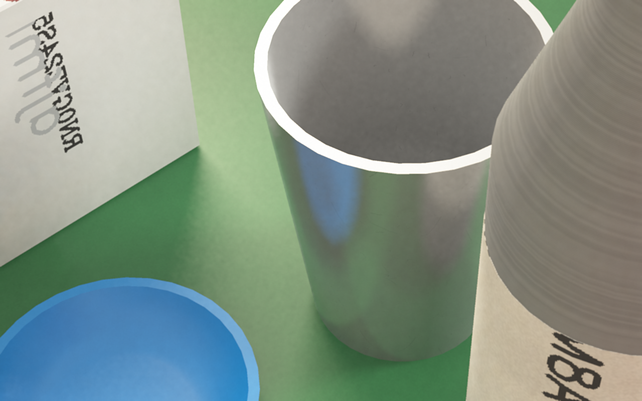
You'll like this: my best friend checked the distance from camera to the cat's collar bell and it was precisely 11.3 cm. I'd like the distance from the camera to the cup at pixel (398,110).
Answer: around 39.4 cm
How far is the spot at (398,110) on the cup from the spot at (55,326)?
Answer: around 11.5 cm
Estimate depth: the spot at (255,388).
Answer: around 37.3 cm
